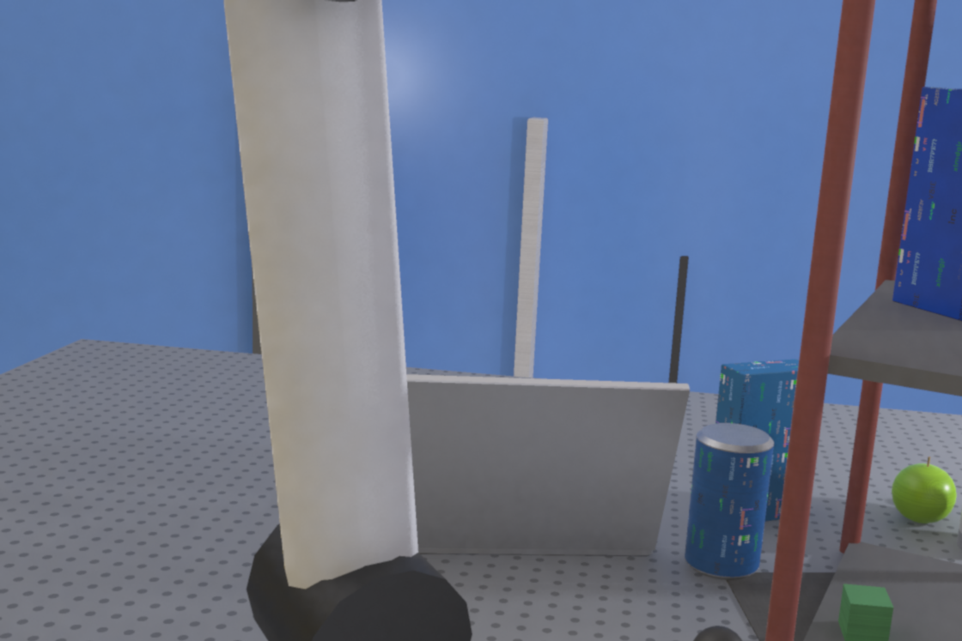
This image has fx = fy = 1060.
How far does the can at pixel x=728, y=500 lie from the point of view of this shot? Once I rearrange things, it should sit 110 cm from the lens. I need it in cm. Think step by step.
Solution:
Real span ≈ 13.3 cm
Opposite edges: (718, 579), (737, 423)
Apparent span = √((737 - 718)² + (579 - 423)²) = 157 px
Distance = focal length × real span / apparent span = 1060 × 13.3 / 157 = 89.8 cm
